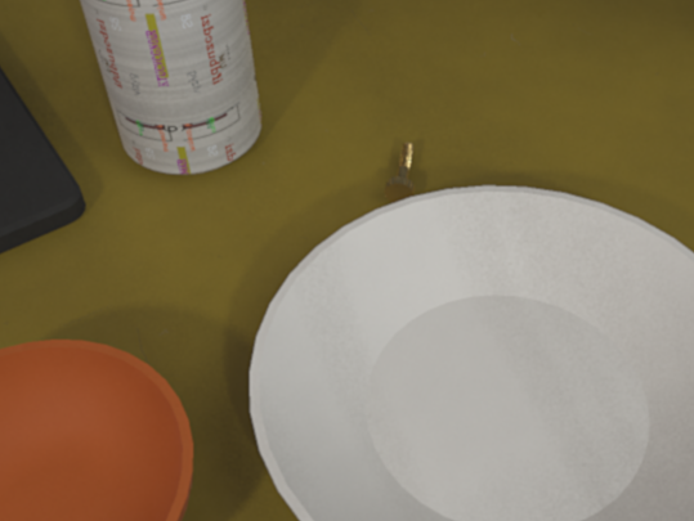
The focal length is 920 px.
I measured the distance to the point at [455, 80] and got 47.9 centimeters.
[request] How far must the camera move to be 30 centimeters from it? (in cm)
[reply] 17.9 centimeters
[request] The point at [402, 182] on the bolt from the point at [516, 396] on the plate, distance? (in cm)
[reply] 11.7 centimeters
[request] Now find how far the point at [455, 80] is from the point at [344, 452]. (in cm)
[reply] 23.2 centimeters
